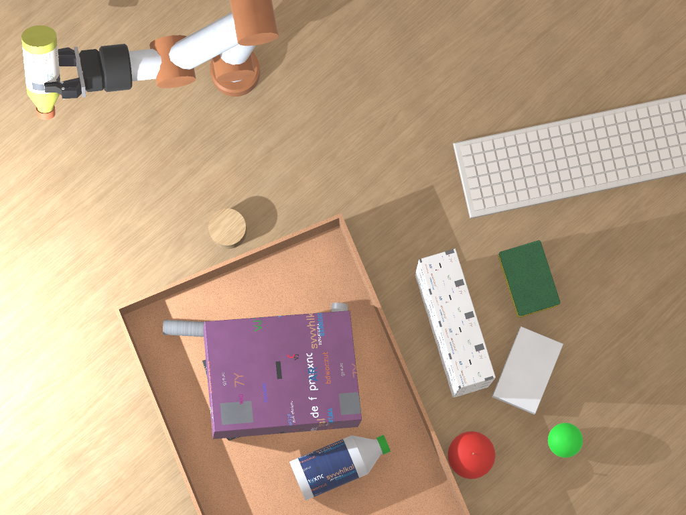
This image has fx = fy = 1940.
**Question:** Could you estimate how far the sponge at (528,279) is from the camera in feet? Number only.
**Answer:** 10.5

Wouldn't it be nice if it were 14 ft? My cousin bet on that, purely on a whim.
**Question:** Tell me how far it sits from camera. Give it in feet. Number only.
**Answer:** 10.5

